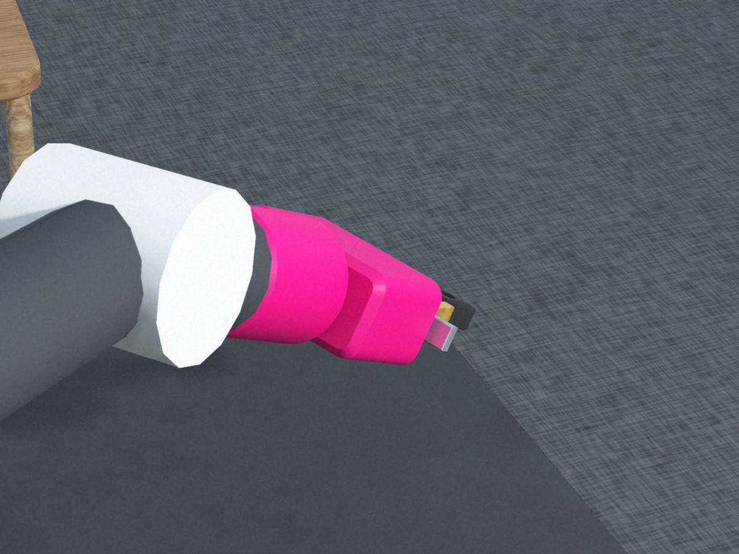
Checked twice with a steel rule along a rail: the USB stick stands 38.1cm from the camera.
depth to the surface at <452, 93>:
345cm
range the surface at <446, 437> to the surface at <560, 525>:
10cm
